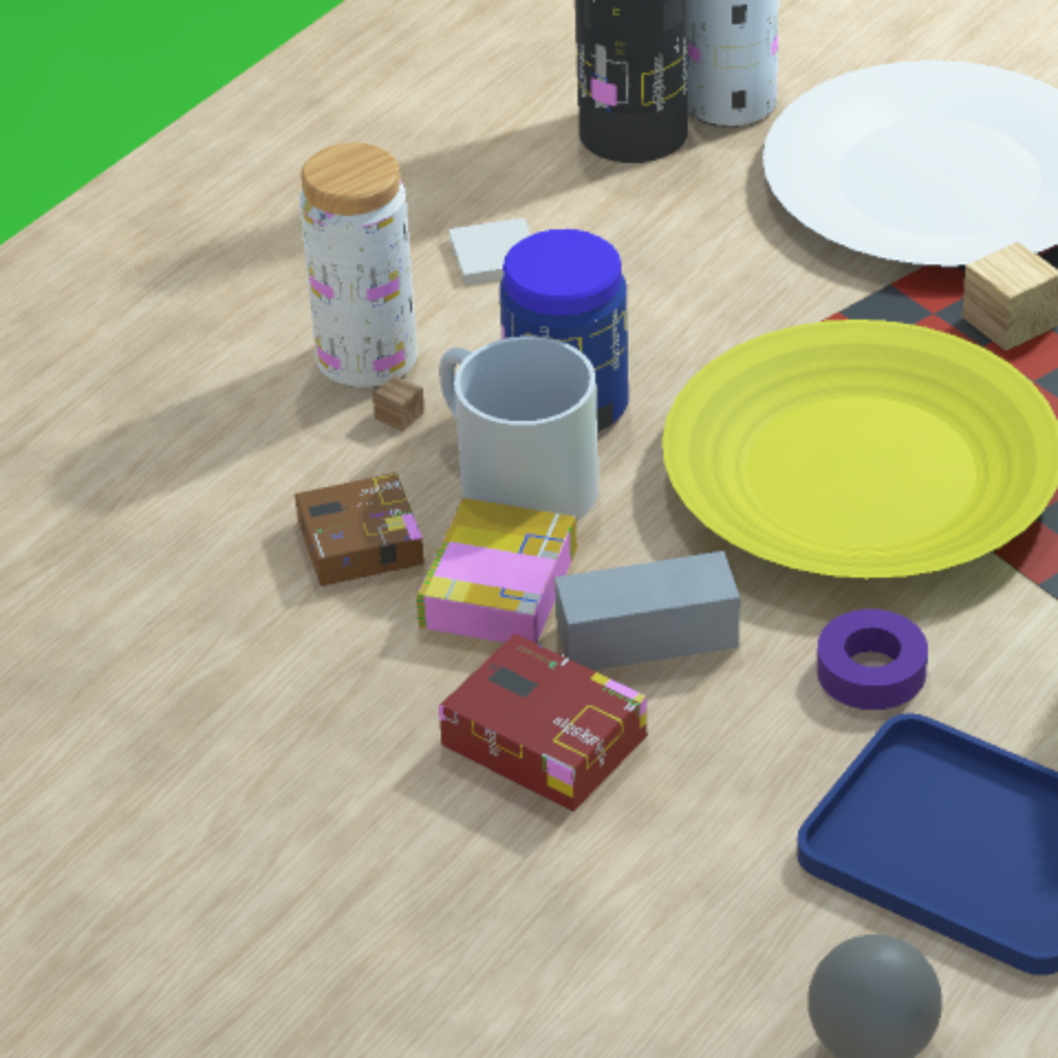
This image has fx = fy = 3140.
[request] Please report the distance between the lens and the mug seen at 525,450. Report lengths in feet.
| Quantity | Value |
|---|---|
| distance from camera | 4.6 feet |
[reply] 4.6 feet
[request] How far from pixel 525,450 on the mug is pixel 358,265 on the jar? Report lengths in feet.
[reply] 0.4 feet
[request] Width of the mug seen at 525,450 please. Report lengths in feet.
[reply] 0.2 feet
